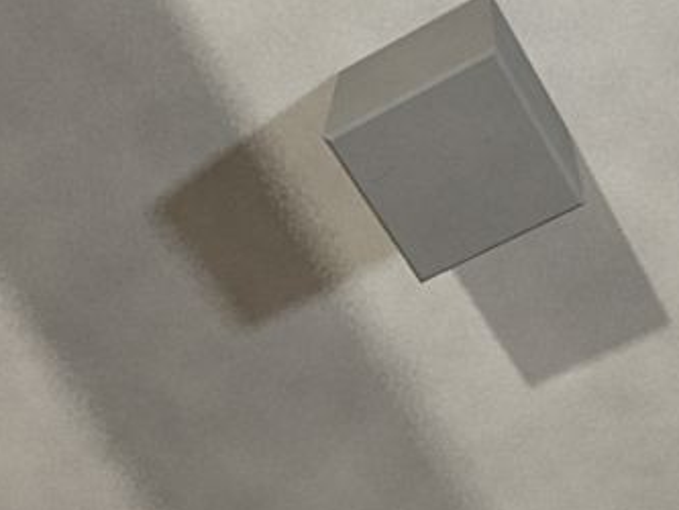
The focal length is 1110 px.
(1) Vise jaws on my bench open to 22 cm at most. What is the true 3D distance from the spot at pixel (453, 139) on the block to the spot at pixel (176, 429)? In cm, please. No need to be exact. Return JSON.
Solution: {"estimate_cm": 12}
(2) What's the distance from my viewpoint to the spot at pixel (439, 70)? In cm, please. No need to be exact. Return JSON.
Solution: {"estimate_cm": 19}
